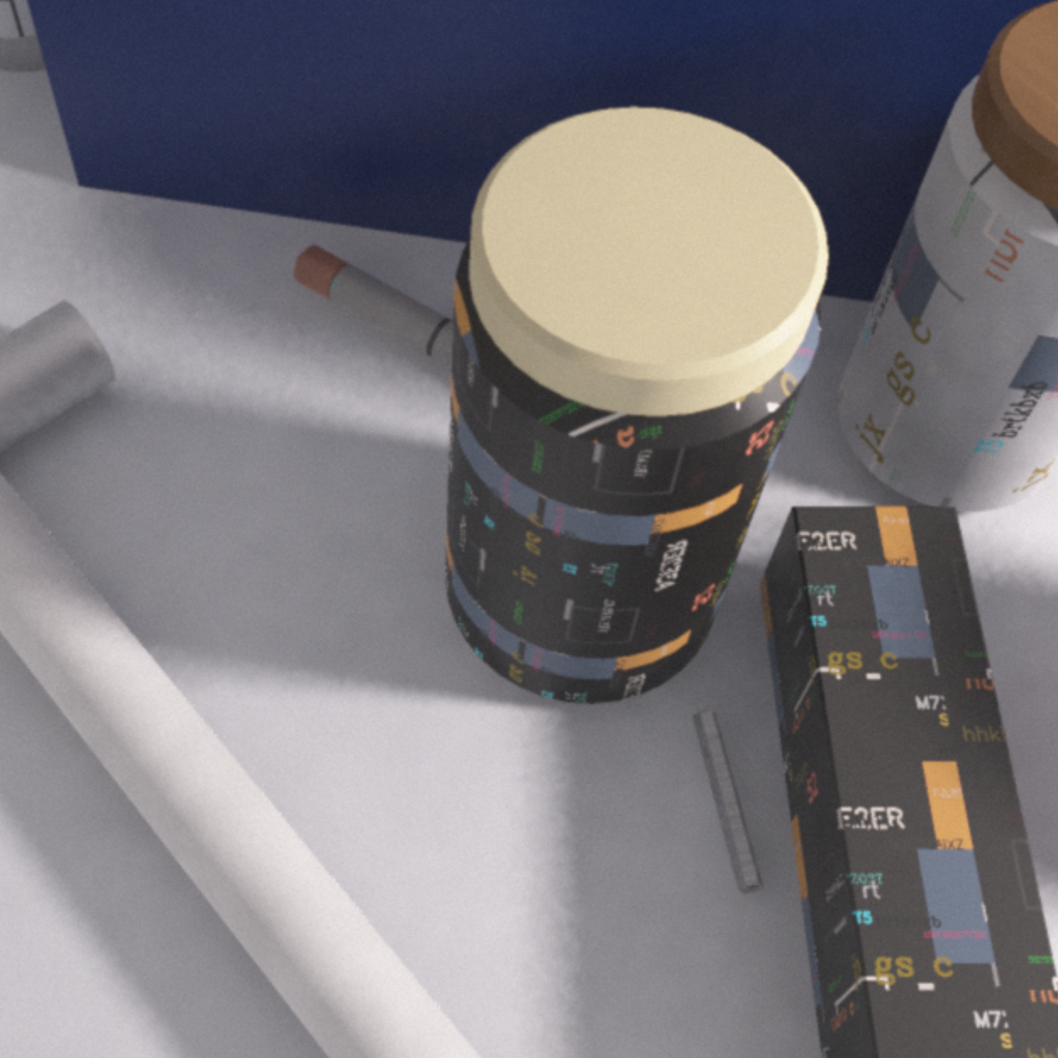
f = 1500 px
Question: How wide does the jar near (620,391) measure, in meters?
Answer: about 0.067 metres

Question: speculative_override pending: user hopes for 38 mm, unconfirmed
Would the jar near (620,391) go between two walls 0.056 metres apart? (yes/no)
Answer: no

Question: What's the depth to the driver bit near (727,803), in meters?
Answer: about 0.361 metres

